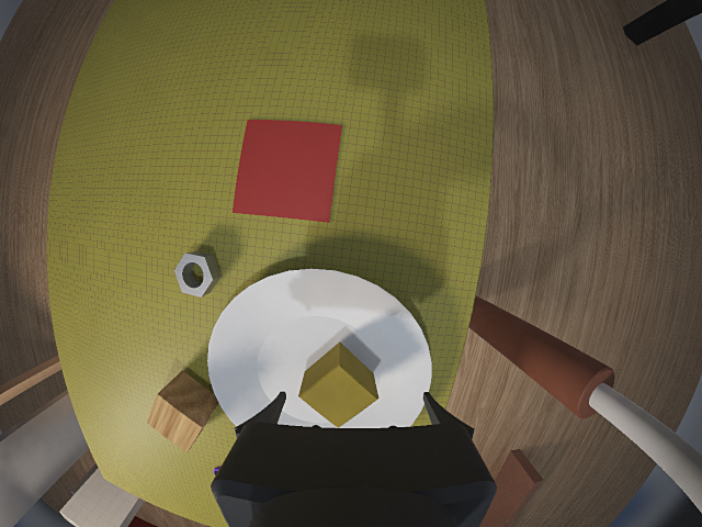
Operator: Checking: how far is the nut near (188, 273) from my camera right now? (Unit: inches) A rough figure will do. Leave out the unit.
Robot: 10
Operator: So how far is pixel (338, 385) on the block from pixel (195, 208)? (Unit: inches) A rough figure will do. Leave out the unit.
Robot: 8
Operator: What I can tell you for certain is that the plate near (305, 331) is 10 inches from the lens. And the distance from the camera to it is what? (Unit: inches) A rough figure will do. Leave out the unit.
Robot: 10
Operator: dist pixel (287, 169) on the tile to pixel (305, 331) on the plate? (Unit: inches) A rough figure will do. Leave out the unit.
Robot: 6
